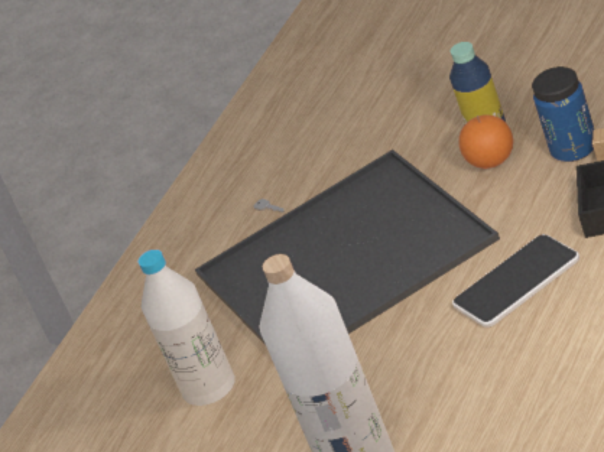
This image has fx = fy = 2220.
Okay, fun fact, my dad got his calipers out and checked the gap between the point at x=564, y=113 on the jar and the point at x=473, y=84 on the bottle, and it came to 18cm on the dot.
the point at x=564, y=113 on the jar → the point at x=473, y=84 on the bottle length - 18cm
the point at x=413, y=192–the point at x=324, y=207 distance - 14cm
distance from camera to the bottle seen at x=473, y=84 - 341cm
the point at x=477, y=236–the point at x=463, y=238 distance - 2cm
